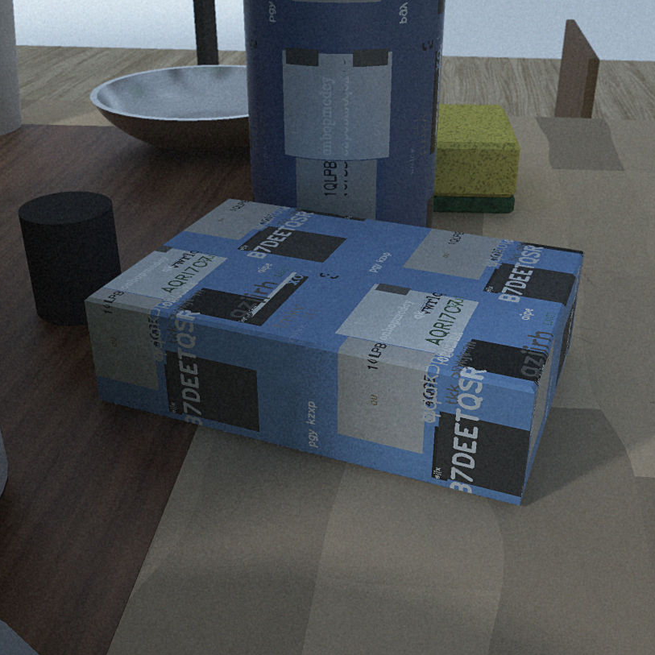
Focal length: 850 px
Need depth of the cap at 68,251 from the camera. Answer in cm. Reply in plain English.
The camera sees the cap at 68,251 at a depth of 23.3 centimeters.
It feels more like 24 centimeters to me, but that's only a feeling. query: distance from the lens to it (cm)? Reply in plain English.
The cap at 68,251 is at a depth of 23.3 centimeters.
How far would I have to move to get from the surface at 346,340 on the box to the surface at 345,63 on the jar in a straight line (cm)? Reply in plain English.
Measured in 3D, the distance from the surface at 346,340 on the box to the surface at 345,63 on the jar is 9.2 centimeters.
